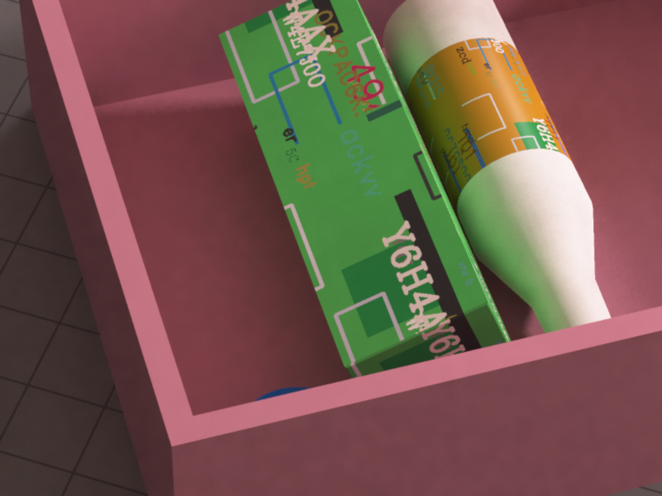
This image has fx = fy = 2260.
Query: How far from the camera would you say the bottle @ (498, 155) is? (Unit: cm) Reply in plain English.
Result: 105.4 cm or so.
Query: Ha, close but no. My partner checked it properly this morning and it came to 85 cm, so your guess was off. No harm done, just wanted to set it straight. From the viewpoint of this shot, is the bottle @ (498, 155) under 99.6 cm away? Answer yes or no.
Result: yes
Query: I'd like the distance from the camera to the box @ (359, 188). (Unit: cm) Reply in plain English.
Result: That's 81.2 cm.
